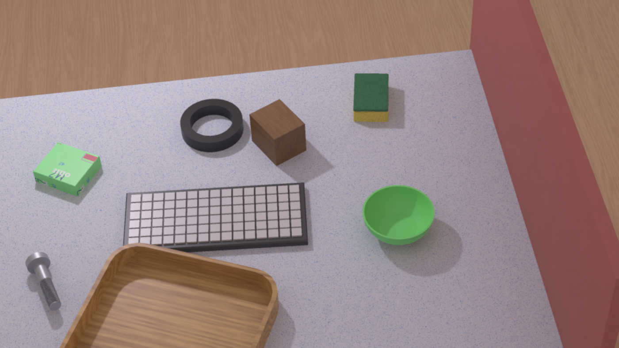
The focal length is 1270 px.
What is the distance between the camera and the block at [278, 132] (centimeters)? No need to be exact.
216 centimetres

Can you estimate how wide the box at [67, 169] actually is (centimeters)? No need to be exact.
9 centimetres

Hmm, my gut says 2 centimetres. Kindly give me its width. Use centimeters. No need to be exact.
9 centimetres

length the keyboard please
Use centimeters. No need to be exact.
30 centimetres

